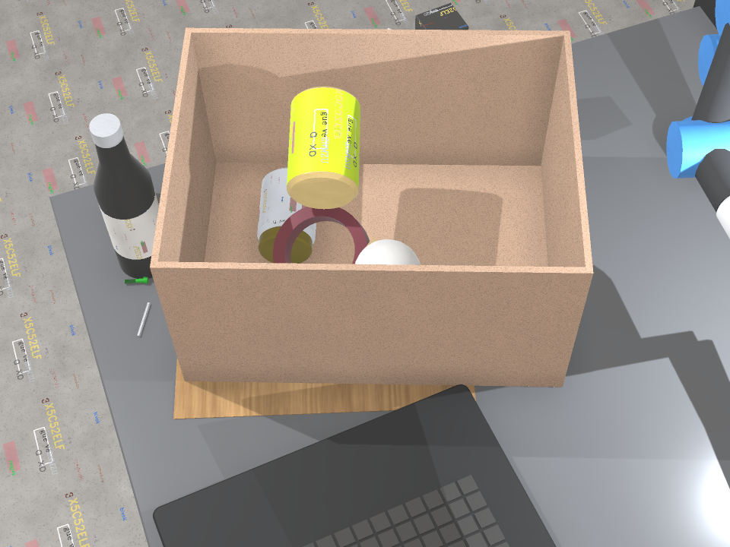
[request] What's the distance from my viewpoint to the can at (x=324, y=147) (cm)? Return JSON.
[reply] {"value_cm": 119}
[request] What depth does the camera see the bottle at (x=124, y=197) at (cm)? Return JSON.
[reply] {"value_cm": 120}
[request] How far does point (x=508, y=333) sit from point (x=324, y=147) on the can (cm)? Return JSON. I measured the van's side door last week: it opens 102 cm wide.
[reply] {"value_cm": 26}
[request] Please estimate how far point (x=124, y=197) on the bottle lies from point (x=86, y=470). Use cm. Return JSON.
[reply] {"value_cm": 97}
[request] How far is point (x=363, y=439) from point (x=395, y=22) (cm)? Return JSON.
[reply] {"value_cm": 160}
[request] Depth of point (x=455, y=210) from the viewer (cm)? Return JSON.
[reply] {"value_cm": 136}
